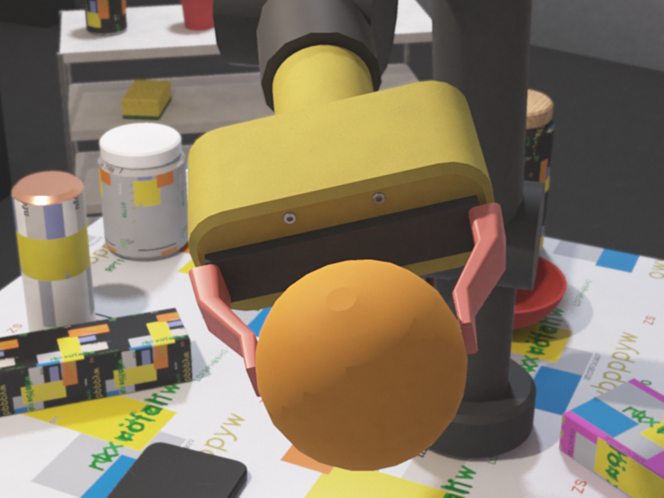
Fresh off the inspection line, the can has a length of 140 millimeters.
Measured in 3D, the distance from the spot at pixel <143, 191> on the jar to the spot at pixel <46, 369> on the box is 265 millimeters.
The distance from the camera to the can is 1064 millimeters.
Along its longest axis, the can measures 140 millimeters.
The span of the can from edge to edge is 60 millimeters.
